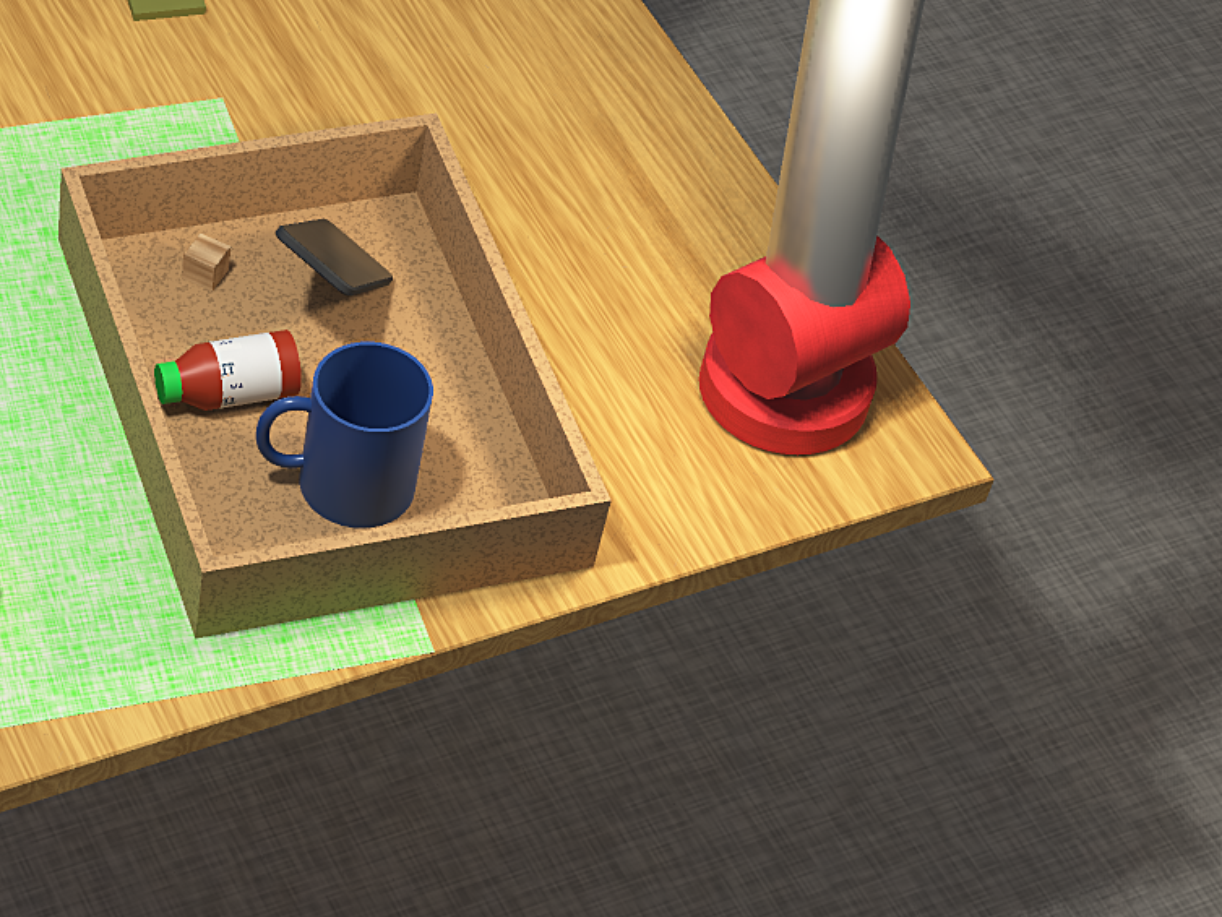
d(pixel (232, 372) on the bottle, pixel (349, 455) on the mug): 0.14 m.
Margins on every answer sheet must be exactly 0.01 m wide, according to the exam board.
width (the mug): 0.12 m.
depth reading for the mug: 2.26 m.
